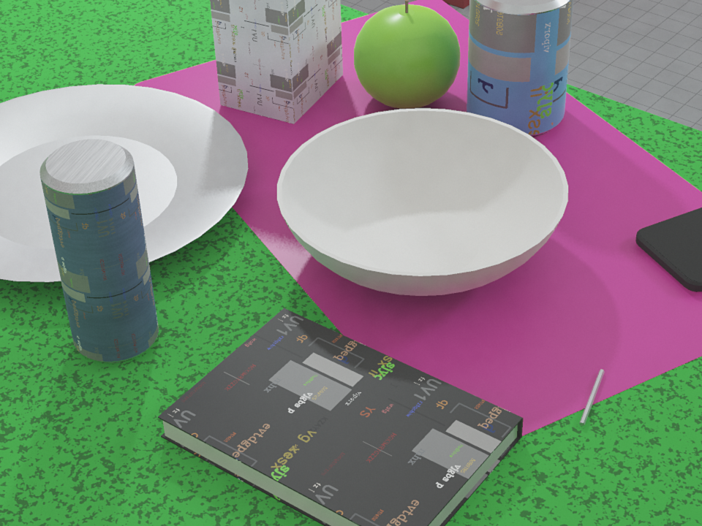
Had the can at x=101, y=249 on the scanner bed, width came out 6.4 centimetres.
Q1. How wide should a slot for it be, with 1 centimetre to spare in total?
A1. 7.4 centimetres

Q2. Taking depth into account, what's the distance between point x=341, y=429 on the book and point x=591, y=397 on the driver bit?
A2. approximately 18.6 centimetres

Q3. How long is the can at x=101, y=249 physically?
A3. approximately 17.2 centimetres

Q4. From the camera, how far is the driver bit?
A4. approximately 100.8 centimetres

